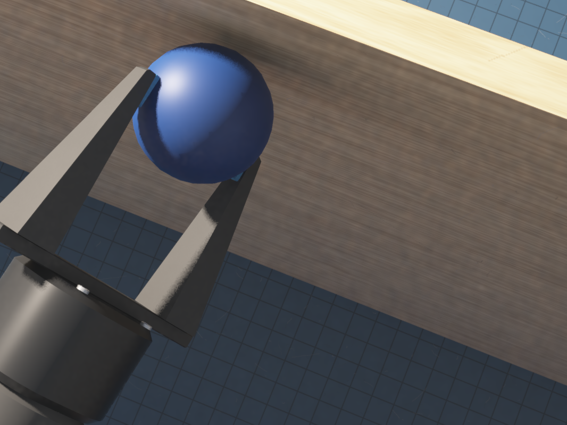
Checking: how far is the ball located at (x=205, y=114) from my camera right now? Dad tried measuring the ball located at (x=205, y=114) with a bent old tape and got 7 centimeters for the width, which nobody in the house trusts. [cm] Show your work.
Physical size ≈ 5.0 cm
Edge pixels: (148, 96), (269, 135)
Apparent size = sqrt((269 - 148)^2 + (135 - 96)^2) = 127 px
Focal length ≈ 1110 px
Depth = focal length * physical size / apparent size = 1110 * 5.0 / 127 = 43.7 cm
